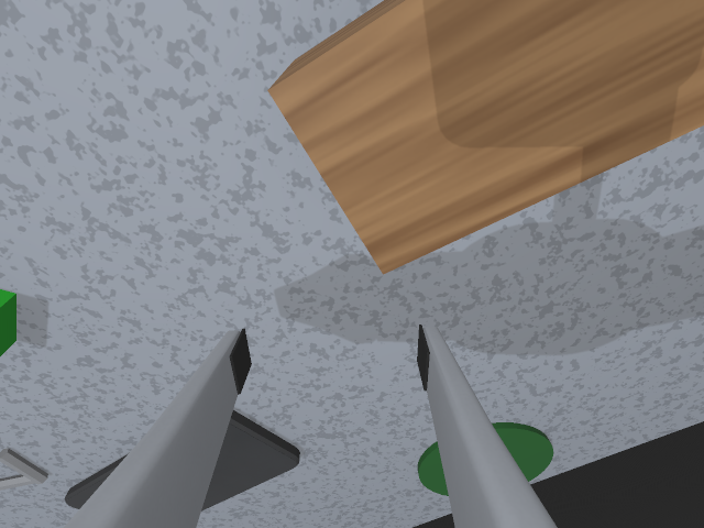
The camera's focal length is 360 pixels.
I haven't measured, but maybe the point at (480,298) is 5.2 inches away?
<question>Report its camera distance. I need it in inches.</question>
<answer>Roughly 6.6 inches from the viewpoint.</answer>
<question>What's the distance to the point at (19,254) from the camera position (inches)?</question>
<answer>The point at (19,254) sits about 5.6 inches away.</answer>
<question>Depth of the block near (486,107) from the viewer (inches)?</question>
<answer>Maybe 2.6 inches.</answer>
